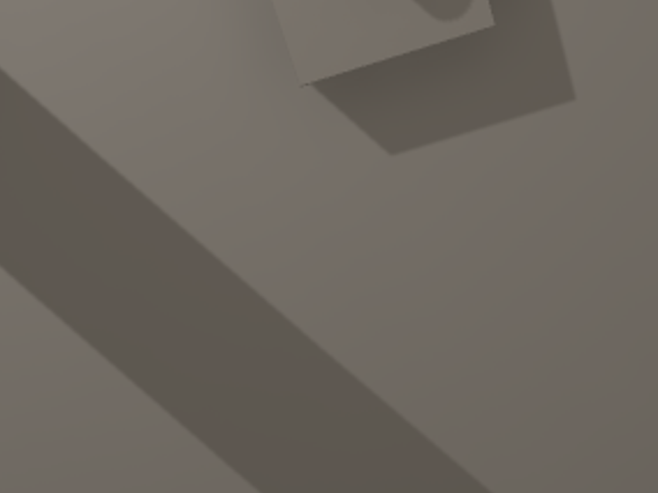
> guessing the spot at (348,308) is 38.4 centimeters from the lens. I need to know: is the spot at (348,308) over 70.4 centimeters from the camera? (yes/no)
No
